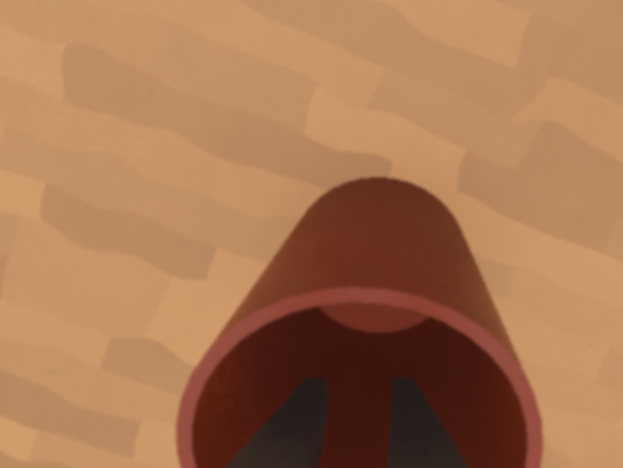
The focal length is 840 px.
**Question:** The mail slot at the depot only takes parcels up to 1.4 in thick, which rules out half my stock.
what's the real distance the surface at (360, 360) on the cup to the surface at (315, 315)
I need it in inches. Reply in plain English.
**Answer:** The segment joining the surface at (360, 360) on the cup and the surface at (315, 315) has a length of 0.7 in.

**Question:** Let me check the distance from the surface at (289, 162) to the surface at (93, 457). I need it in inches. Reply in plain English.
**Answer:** The segment joining the surface at (289, 162) and the surface at (93, 457) has a length of 4.7 in.

